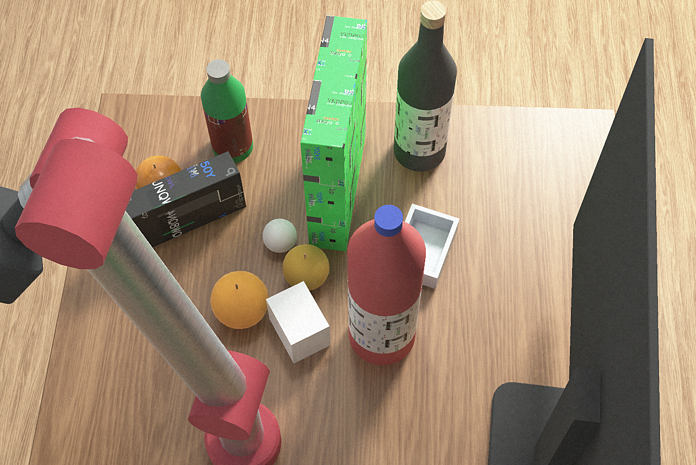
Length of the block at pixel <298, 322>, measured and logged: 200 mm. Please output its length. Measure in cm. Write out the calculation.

Physical size = 20.0 cm (your figure)
Answer: 20.0 cm
